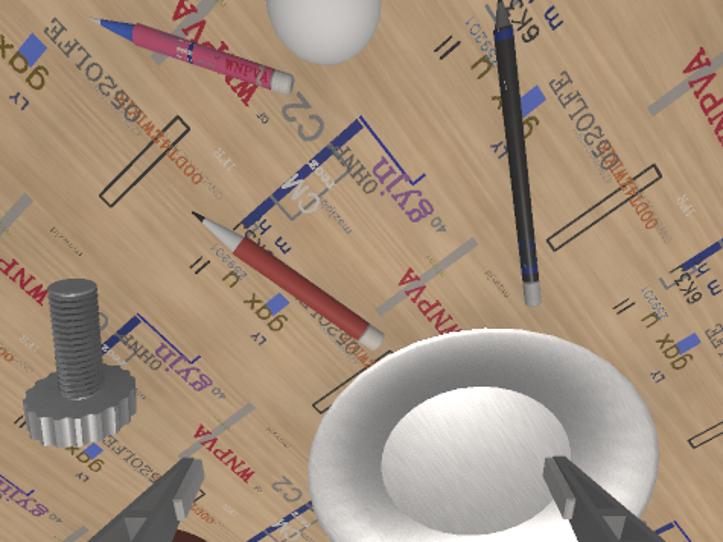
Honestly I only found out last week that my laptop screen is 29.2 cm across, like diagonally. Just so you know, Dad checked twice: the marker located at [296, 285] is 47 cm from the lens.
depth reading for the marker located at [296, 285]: 47 cm
